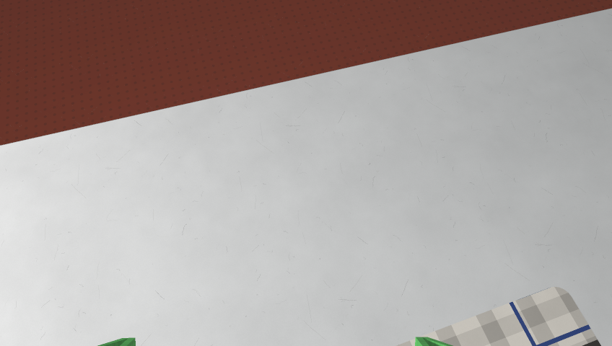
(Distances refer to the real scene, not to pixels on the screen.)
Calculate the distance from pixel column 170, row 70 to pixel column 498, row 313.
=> It comes to 152.8cm.
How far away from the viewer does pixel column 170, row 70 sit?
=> Estimated at 166.6cm.
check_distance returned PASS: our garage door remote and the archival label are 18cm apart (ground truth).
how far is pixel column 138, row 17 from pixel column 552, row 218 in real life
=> About 175cm apart.
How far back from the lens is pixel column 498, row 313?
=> 35.8cm or so.
